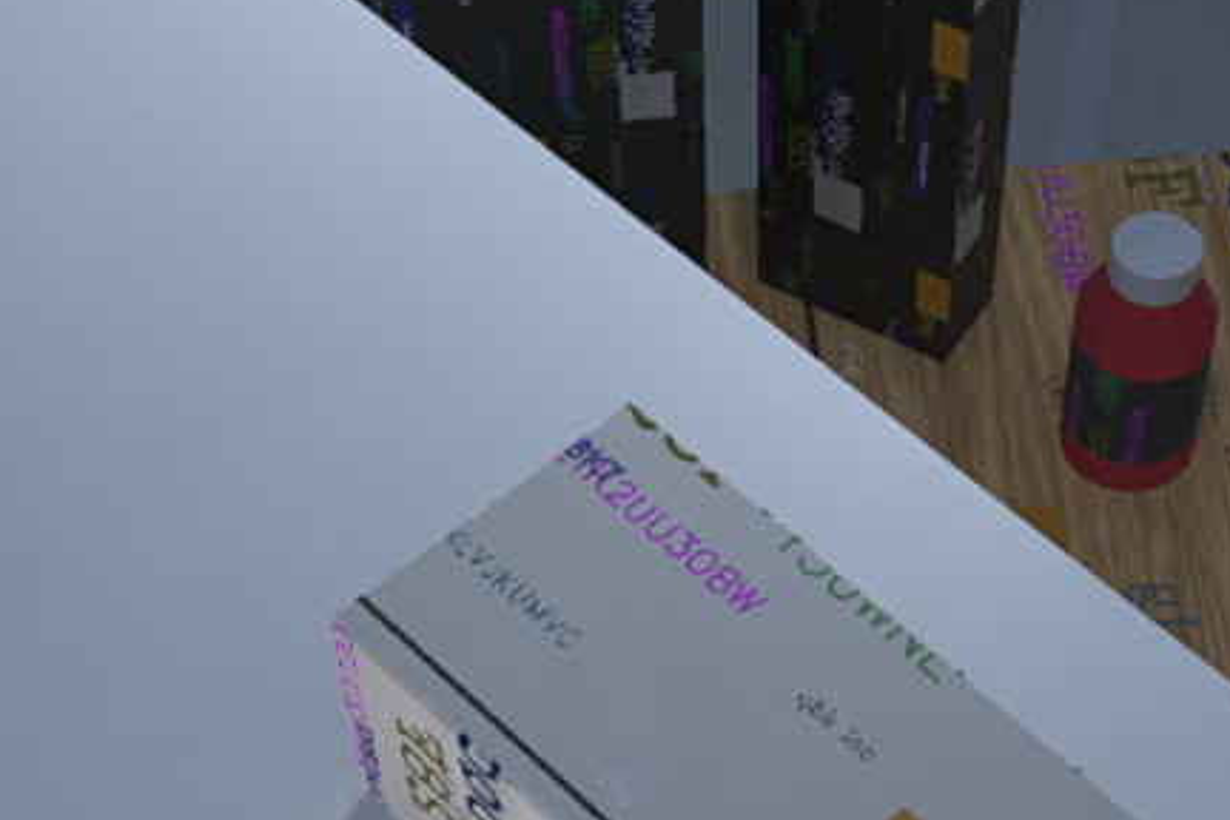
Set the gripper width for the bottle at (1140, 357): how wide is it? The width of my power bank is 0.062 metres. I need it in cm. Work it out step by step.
Depth ≈ 102.0 cm
Edges: (1072, 340), (1210, 363)
Size in pixels = √((1210 - 1072)² + (363 - 340)²) = 140 px
Focal length ≈ 3020 px
Actual size = depth × size in pixels / focal length = 102.0 × 140 / 3020 = 4.7 cm
